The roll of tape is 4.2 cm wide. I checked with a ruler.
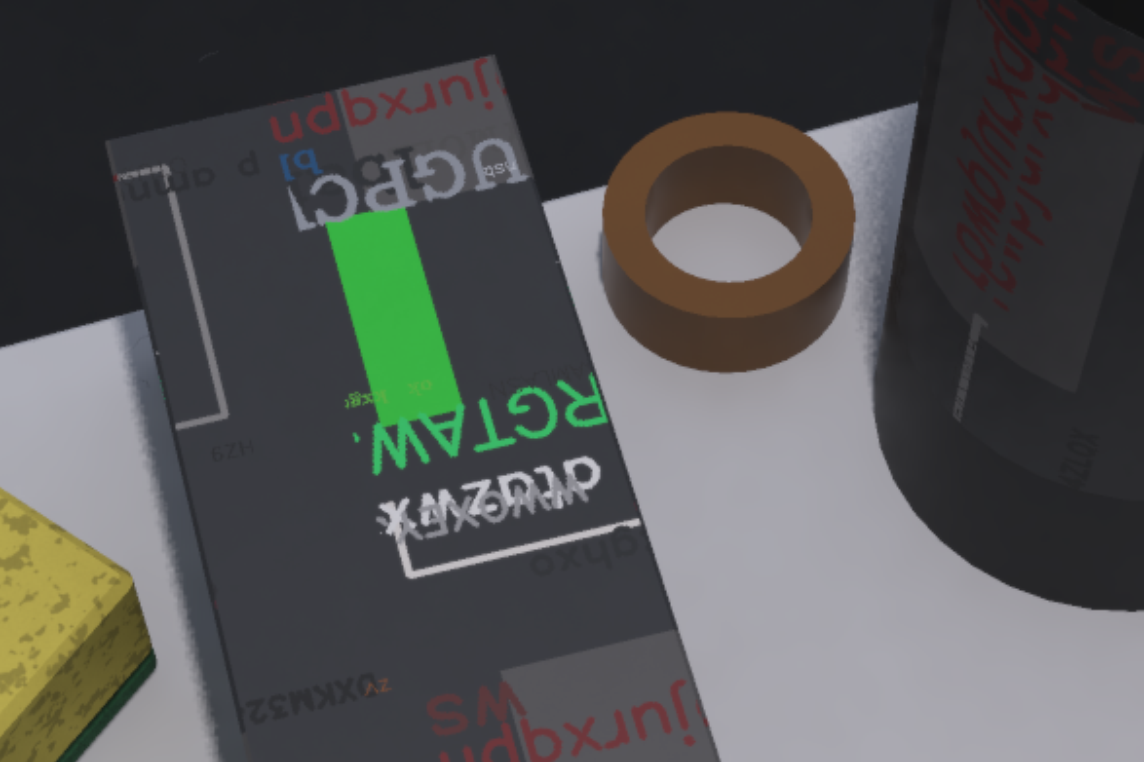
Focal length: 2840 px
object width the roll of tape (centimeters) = 4.2
